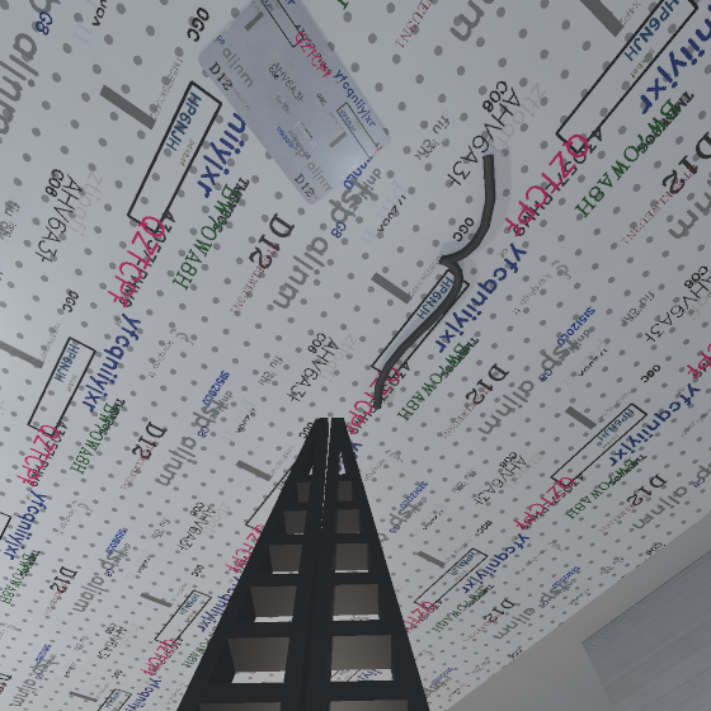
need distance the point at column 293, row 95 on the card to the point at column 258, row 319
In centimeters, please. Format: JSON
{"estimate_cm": 12.2}

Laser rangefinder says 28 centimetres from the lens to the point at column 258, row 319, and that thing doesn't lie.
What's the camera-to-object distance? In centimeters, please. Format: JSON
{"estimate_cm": 28}

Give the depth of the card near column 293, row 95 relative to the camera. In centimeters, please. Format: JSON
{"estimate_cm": 22.8}

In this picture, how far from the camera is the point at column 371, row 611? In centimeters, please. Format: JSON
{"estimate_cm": 9.2}

